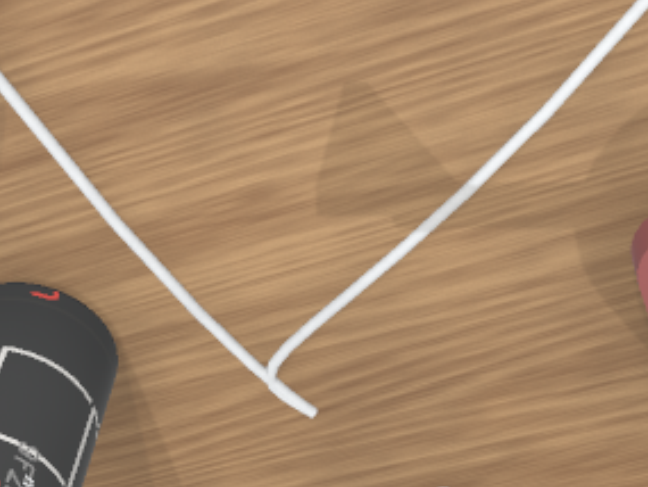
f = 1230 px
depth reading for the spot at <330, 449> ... 40.2 centimeters.
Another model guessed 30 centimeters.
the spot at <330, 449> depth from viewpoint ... 40.2 centimeters.
